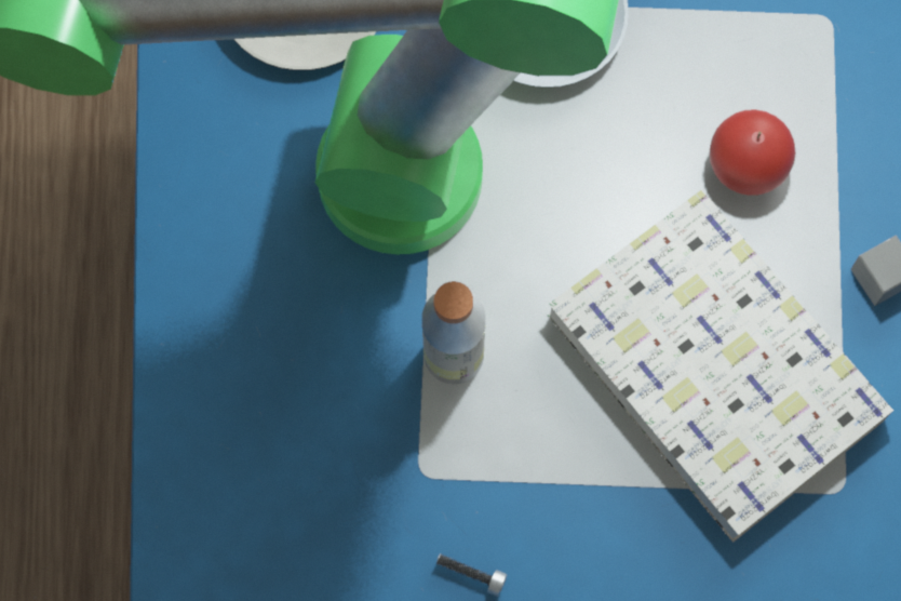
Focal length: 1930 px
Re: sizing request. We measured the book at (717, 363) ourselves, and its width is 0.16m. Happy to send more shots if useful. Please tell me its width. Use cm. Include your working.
True span = 16.0 cm (your figure)
No estimate is needed, so the answer is 16.0 cm.
